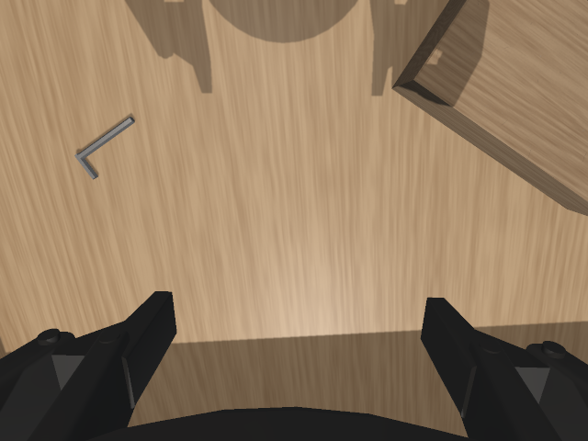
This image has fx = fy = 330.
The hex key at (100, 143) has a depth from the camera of 192 millimetres.
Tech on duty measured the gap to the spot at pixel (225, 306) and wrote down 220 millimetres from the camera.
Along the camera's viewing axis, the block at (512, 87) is 142 millimetres out.
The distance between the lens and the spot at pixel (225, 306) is 220 millimetres.
